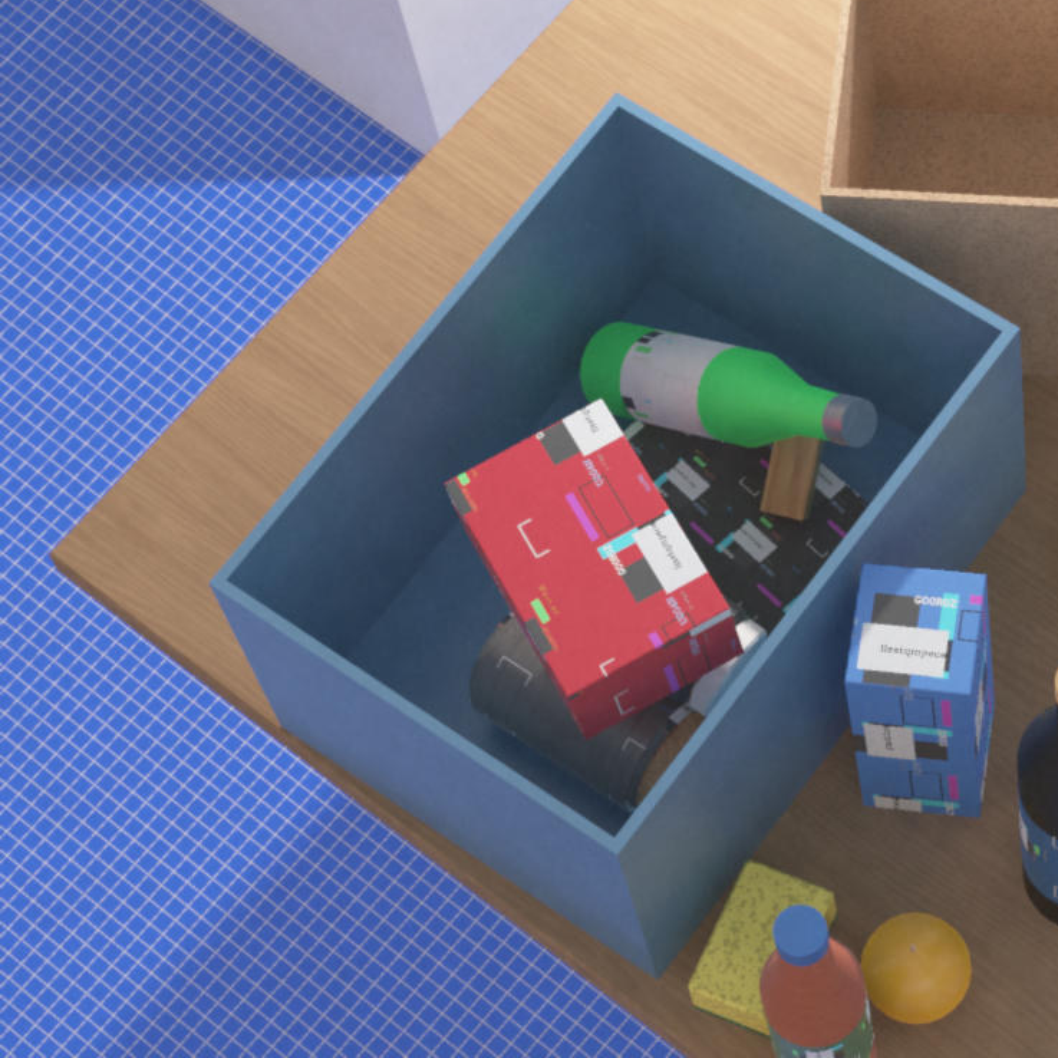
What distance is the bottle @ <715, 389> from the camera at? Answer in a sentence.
It's roughly 2.37 meters from the lens.
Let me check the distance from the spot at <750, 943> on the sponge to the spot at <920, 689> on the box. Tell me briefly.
About 0.22 meters apart.
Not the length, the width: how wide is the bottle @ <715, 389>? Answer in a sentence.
It measures about 0.06 meters.
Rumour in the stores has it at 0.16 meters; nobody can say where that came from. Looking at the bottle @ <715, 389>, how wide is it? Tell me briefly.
Around 0.06 meters across.
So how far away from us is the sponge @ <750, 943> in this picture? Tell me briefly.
2.3 meters or so.
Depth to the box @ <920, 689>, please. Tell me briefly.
About 2.19 meters.
